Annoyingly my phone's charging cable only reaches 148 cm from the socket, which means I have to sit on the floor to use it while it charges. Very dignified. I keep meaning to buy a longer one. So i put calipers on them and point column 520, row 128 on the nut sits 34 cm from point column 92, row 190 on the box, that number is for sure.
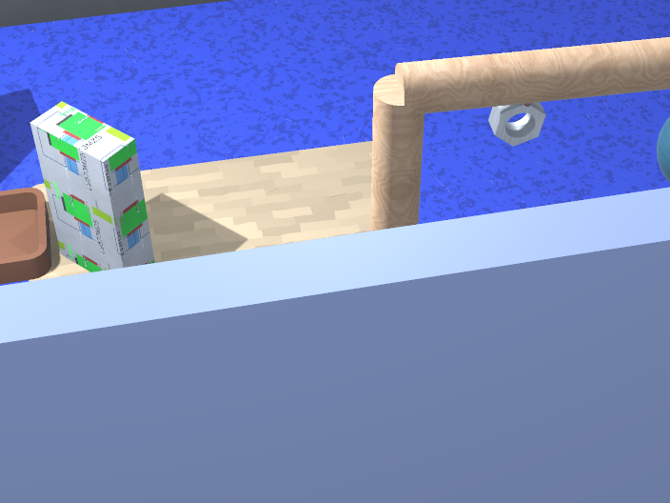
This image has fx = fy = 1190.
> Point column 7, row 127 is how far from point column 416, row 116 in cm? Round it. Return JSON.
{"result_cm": 55}
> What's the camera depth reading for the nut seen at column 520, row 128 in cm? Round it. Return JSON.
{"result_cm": 47}
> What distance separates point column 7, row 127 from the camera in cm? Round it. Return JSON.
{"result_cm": 91}
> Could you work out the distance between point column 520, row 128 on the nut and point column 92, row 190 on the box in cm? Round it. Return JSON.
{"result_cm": 34}
